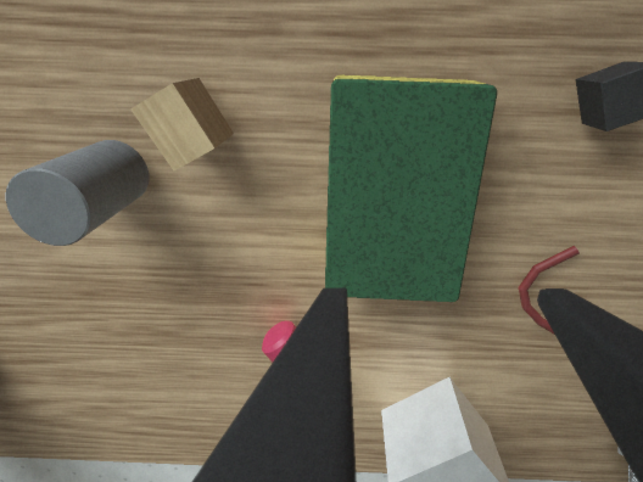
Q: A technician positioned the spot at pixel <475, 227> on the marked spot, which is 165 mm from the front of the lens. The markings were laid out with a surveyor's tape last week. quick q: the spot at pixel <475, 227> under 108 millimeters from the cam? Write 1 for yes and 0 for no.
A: 0
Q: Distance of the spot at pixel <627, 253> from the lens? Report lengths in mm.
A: 166
